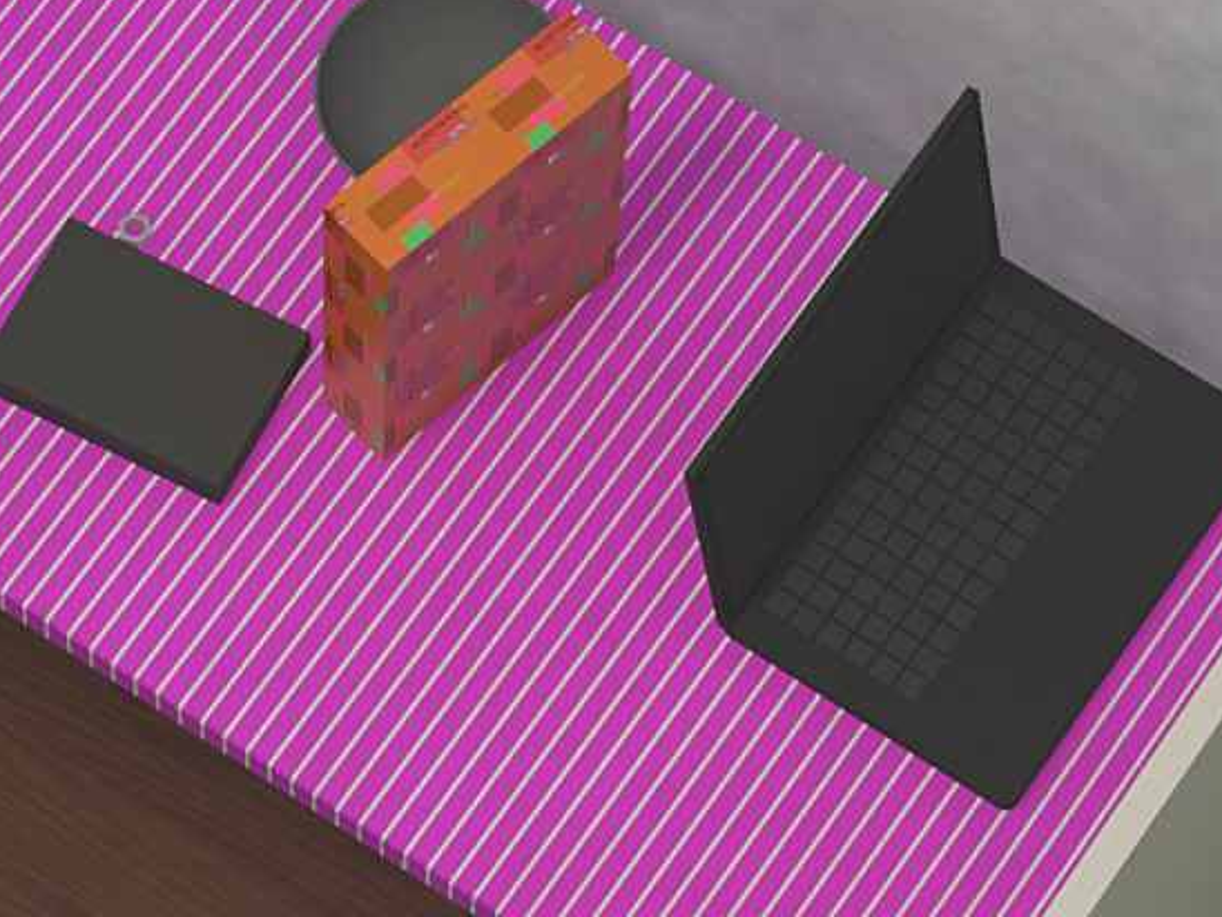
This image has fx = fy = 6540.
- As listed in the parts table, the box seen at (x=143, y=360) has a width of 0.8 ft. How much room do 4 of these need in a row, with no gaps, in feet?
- 3.2 ft.
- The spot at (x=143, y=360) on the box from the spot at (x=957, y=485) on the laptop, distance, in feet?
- ~2.3 ft.
